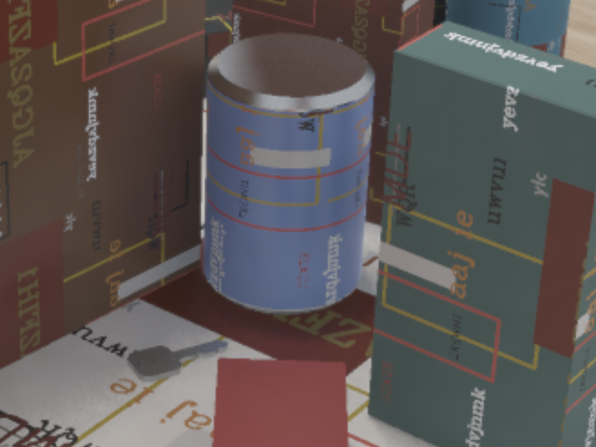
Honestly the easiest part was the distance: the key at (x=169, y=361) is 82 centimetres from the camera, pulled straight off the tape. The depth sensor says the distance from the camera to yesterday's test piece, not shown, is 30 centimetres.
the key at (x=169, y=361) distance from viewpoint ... 82 centimetres.
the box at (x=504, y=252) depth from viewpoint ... 72 centimetres.
